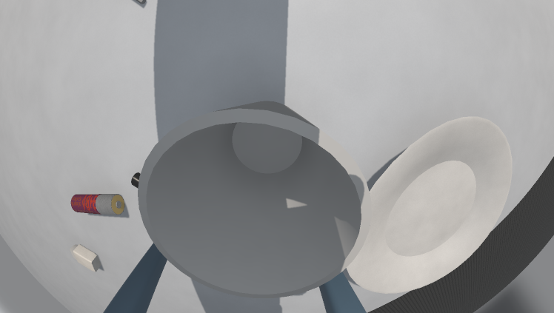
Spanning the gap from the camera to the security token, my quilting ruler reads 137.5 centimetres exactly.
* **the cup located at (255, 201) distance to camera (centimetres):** 11.6
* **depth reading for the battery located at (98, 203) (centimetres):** 14.2
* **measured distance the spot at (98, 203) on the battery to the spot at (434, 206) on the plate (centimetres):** 27.9
